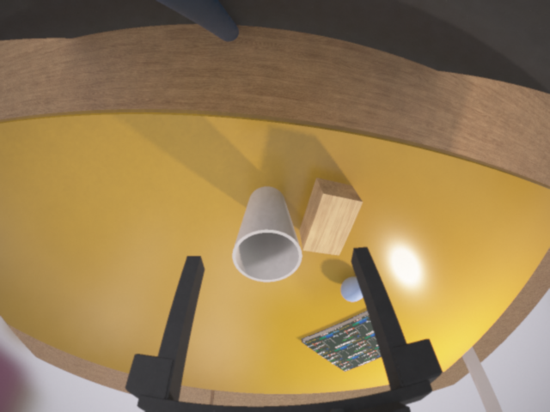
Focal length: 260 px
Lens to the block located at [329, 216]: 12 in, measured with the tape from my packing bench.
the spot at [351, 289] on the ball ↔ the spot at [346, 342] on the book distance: 9 in
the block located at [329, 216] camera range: 12 in
